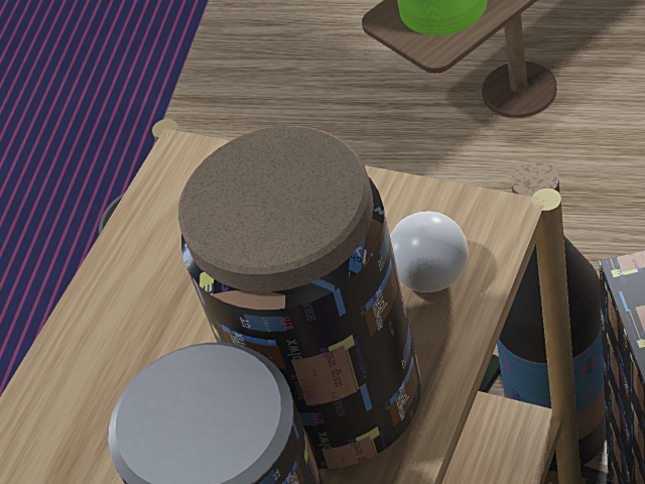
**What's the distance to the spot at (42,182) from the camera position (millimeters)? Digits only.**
2352

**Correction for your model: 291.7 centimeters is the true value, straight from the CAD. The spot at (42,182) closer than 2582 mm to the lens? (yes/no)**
no

